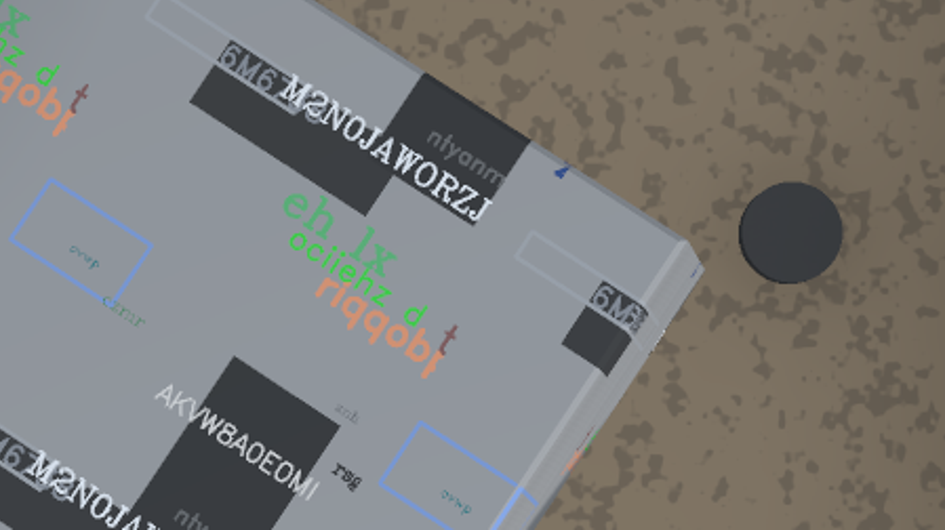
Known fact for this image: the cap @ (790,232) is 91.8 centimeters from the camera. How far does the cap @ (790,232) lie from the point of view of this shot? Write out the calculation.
Distance from the camera = 91.8 cm (given)
Answer: 91.8 cm
